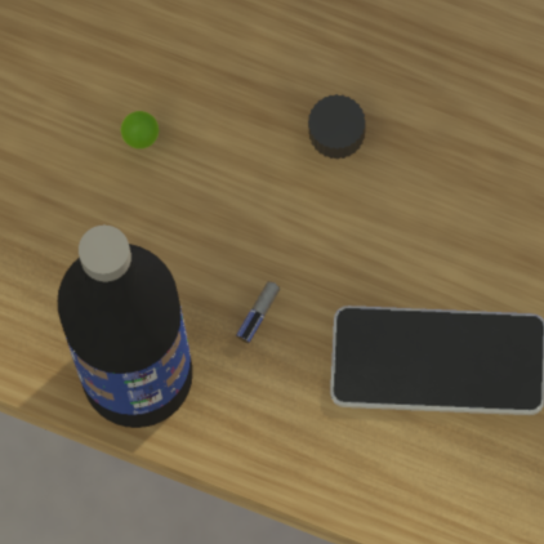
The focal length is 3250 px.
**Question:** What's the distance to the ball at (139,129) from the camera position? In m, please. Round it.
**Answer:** About 2.2m.

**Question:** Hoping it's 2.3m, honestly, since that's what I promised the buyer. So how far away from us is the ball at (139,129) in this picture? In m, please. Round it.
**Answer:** About 2.2m.

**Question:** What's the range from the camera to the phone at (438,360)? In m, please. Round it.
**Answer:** About 2.2m.

